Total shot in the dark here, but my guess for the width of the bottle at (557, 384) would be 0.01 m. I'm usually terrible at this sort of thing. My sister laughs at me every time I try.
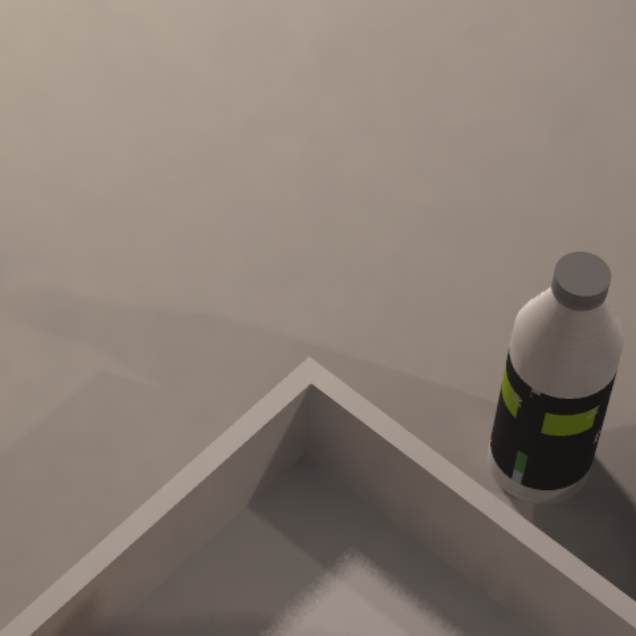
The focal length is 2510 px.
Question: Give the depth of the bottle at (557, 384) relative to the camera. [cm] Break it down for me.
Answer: Physical span ≈ 5.8 cm
Opposite edges: (507, 364), (611, 390)
Apparent span = √((611 − 507)² + (390 − 364)²) = 107 px
Depth = focal length × physical span ÷ apparent span = 2510 × 5.8 ÷ 107 = 136.1 cm
